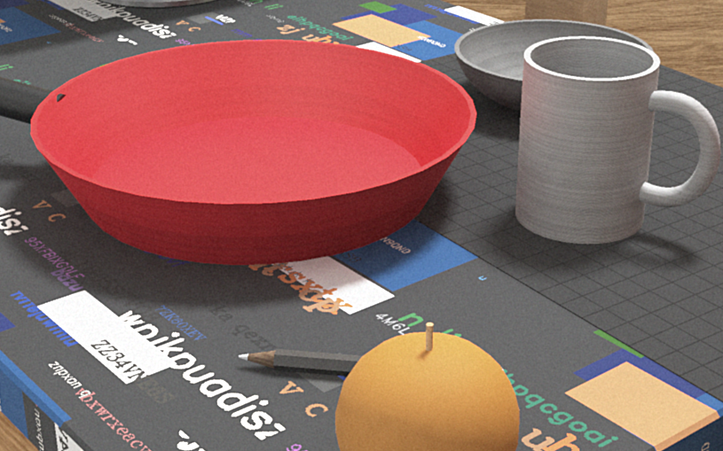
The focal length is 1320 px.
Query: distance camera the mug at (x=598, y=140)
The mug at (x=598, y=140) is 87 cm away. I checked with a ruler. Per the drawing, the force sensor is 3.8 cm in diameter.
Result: 87 cm
